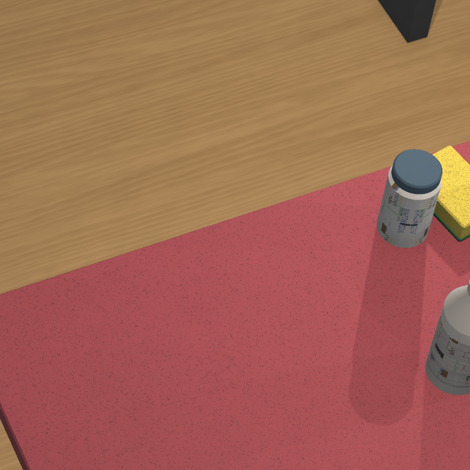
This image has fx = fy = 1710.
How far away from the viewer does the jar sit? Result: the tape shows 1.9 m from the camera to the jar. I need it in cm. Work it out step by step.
Distance = 190.0 cm (given)
There's nothing to calculate: the depth is 190.0 cm.
